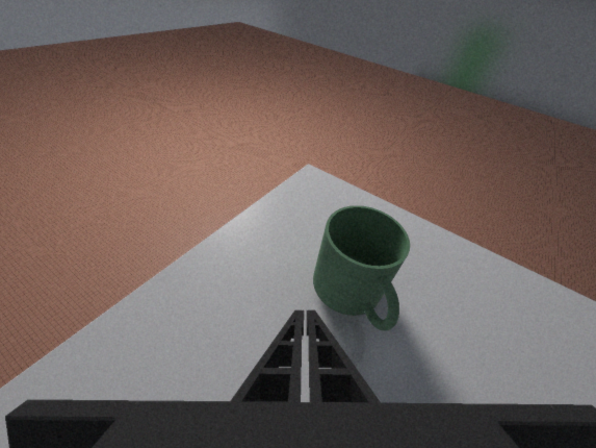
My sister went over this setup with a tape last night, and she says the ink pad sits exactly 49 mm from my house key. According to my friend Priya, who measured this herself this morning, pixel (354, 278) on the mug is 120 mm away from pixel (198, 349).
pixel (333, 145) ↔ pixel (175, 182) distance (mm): 965
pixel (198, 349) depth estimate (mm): 195
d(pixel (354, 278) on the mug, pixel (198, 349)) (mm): 120
